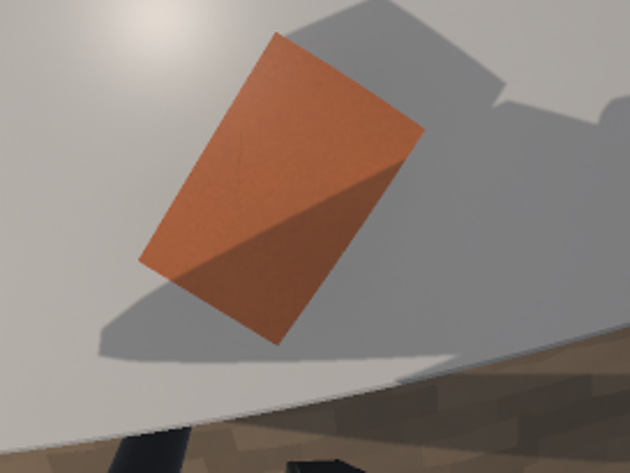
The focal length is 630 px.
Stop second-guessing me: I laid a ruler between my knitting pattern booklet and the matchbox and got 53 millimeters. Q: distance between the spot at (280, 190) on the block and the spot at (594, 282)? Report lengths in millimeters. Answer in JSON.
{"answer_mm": 64}
